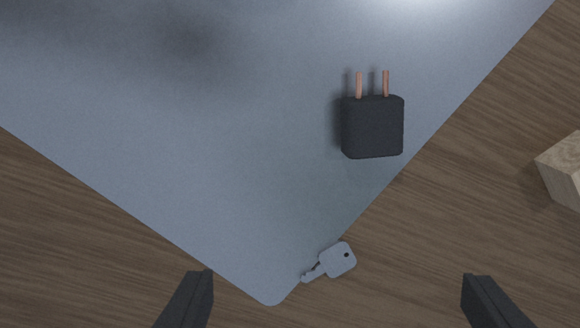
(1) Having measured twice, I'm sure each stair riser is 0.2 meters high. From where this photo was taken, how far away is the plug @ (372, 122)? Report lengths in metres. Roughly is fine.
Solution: 0.34
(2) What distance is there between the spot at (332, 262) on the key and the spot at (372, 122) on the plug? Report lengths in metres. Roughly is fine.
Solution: 0.12
